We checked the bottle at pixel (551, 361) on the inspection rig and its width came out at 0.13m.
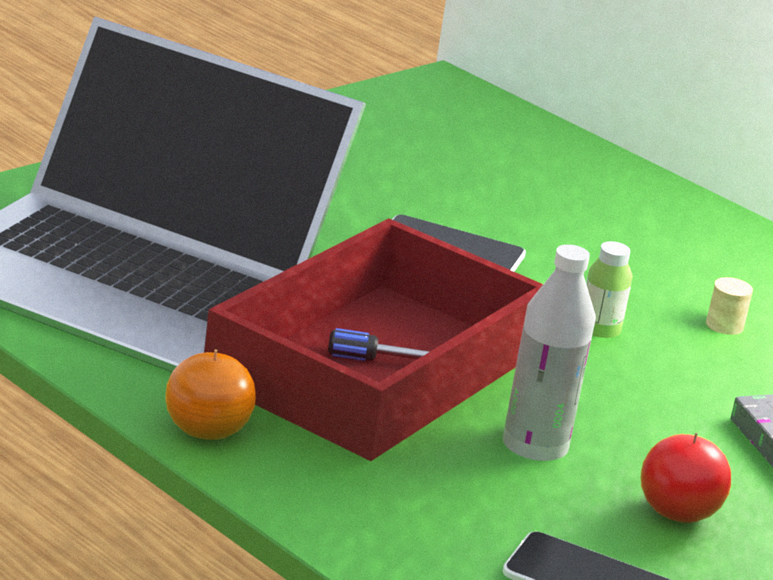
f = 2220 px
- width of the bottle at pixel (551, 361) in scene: 0.13m
